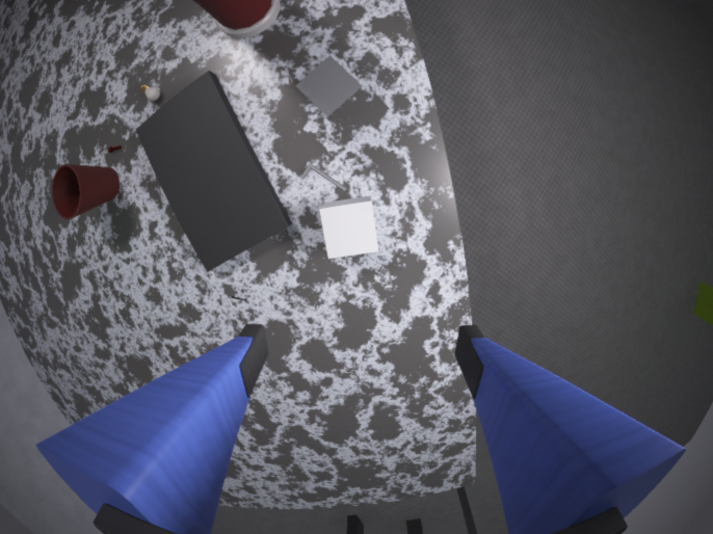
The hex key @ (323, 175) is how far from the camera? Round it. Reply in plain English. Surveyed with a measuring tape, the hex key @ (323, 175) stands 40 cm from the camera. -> 40 cm, going by the figure you gave.
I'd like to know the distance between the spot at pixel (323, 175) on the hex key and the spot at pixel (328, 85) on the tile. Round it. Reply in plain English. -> 12 cm
